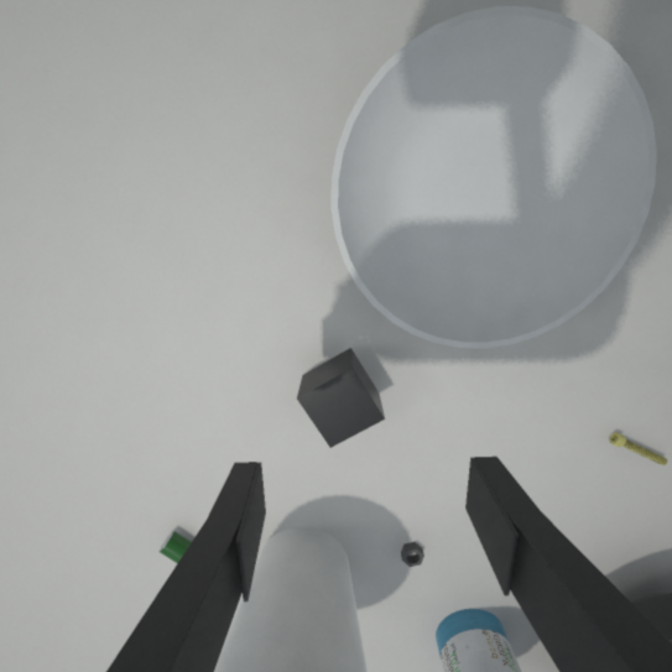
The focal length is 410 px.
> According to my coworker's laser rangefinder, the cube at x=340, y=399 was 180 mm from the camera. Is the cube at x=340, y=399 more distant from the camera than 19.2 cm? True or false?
false
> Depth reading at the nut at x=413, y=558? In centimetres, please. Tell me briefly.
The camera is 23.5 cm from the nut at x=413, y=558.
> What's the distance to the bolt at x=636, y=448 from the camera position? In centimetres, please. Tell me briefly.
That's 21.2 cm.
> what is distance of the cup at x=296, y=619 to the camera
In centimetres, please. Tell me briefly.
The depth is 17.1 cm.
